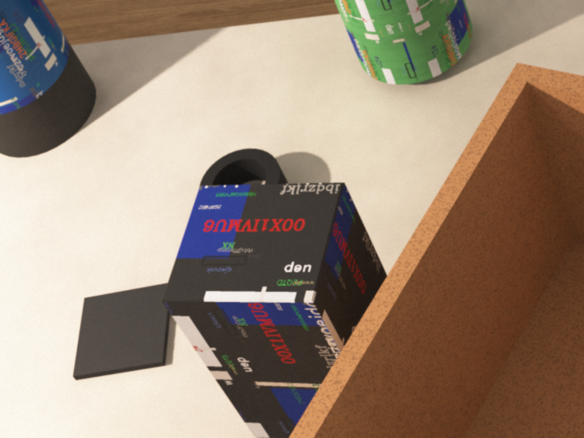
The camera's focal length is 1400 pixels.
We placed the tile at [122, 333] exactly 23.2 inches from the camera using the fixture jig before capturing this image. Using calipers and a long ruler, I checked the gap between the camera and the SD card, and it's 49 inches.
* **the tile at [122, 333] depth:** 23.2 inches.
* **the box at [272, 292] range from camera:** 18 inches.
